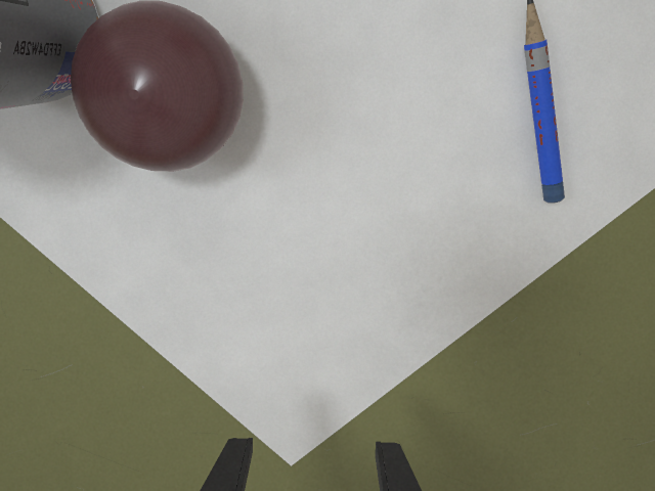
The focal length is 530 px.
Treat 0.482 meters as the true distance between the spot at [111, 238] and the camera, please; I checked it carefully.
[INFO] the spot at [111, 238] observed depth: 0.482 meters
